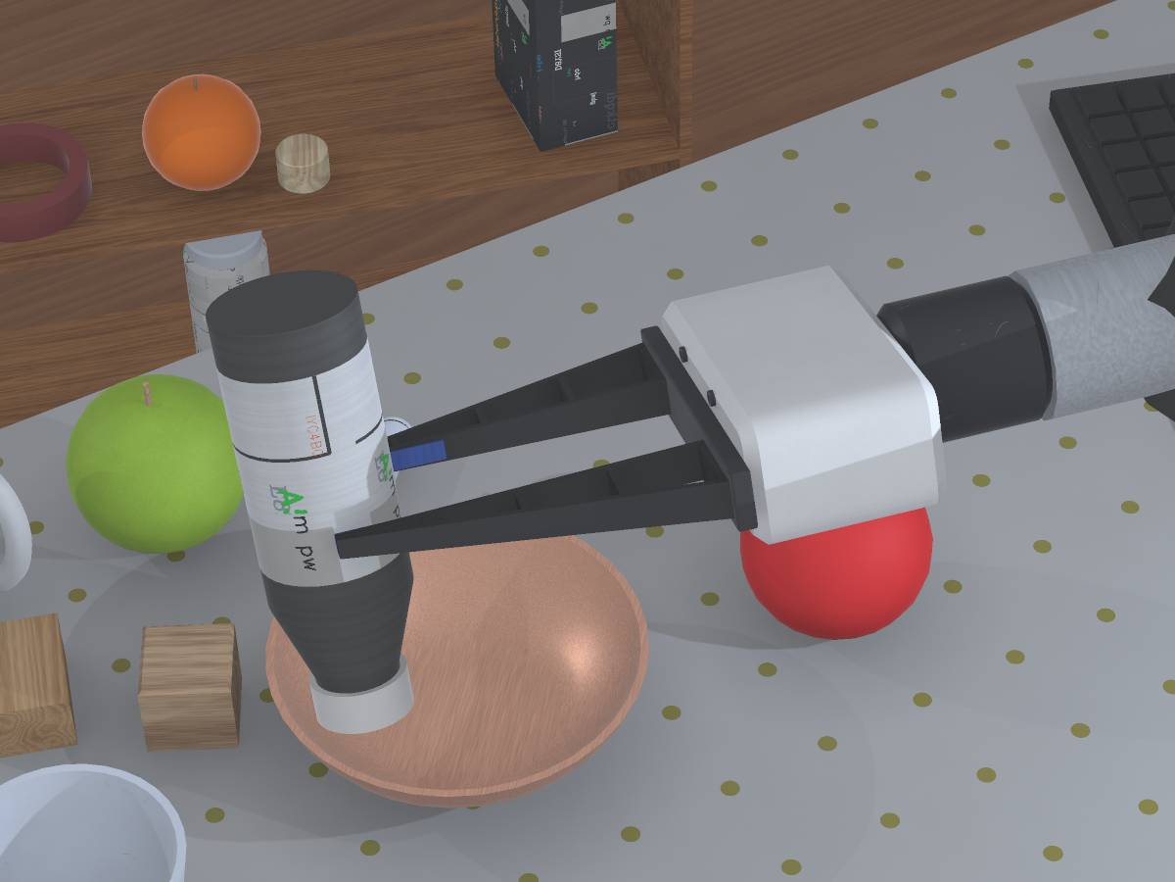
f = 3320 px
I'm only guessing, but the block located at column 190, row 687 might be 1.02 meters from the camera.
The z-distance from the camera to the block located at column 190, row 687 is 1.214 meters.
